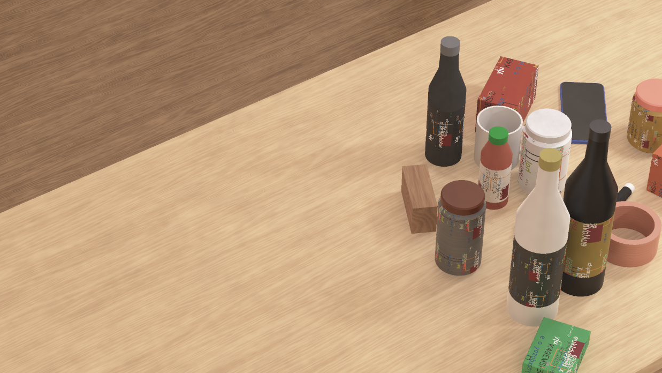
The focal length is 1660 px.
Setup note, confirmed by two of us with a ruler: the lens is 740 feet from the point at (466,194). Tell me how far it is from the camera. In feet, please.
Roughly 8 feet. The 740 feet figure must have the wrong number or unit.
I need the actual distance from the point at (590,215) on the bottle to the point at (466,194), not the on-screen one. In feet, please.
0.6 feet.
